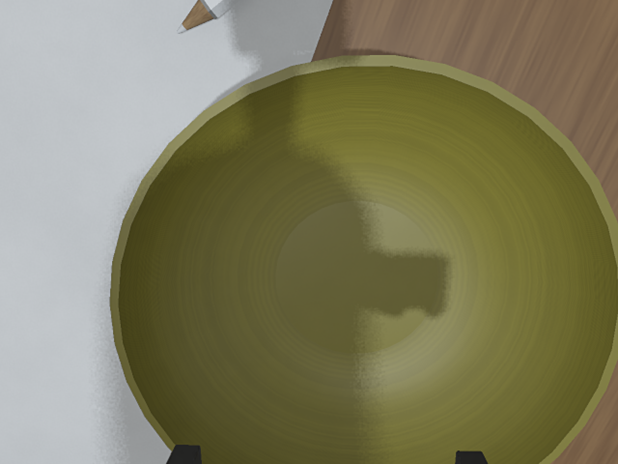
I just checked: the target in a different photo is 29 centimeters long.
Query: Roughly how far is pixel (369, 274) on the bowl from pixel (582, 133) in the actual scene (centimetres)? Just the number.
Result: 10.1
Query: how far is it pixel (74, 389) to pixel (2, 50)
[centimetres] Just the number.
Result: 15.2
